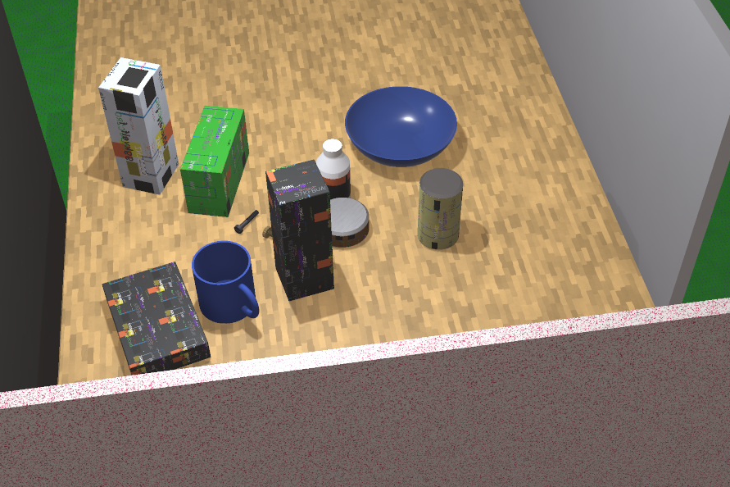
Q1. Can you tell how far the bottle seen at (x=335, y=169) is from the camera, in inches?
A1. 65.1

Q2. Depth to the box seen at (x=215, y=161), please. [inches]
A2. 65

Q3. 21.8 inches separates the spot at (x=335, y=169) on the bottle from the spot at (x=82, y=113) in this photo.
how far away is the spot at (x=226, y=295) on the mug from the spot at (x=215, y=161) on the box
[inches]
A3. 10.3

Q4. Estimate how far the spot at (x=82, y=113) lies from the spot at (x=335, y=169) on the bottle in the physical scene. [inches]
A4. 21.8

